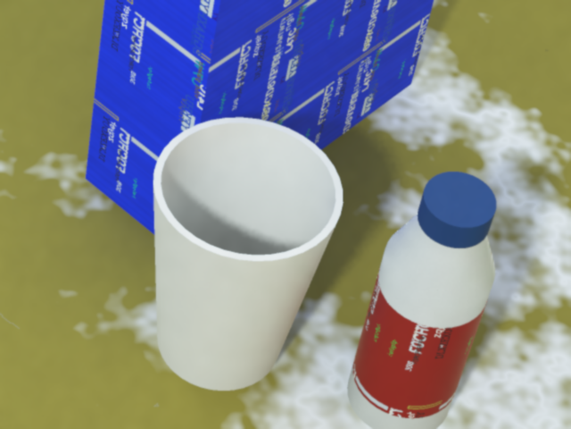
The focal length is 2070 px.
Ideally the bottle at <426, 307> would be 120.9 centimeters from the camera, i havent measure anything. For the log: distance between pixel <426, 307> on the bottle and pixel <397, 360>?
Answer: around 3.9 centimeters
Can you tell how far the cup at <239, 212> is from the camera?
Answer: around 91.7 centimeters
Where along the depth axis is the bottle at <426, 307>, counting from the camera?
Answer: around 84.9 centimeters
